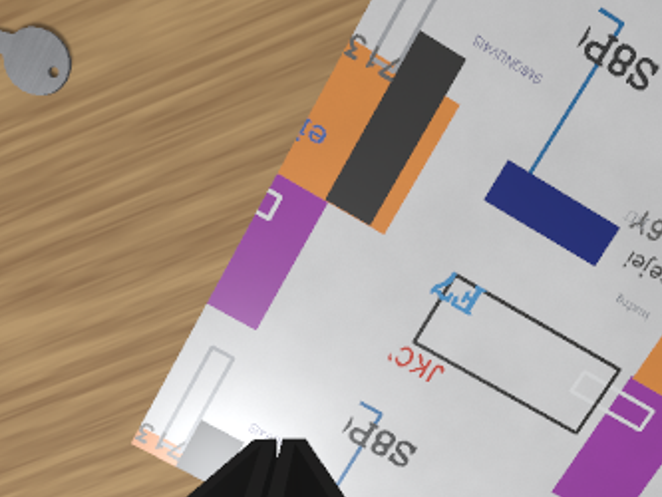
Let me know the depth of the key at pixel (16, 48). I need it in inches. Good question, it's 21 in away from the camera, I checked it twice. 21 in
